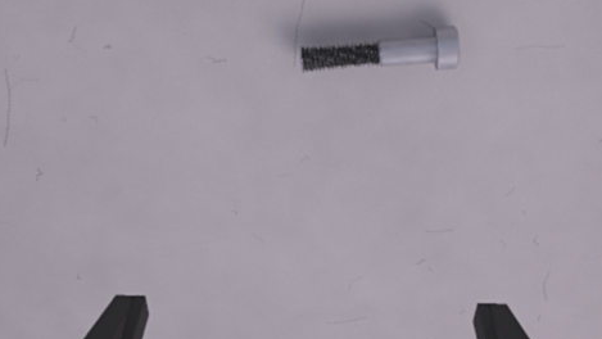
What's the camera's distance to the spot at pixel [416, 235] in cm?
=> 24.6
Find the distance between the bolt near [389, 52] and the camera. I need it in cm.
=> 18.8
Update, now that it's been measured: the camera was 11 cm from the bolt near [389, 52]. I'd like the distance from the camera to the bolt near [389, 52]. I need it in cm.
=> 11
